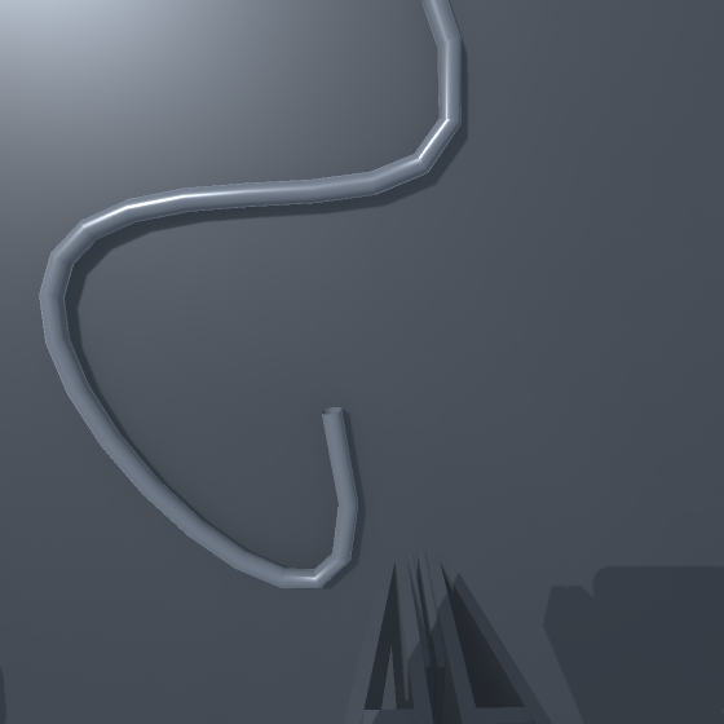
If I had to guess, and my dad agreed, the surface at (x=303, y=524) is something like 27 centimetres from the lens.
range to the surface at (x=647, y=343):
17 centimetres
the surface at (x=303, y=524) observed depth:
18 centimetres
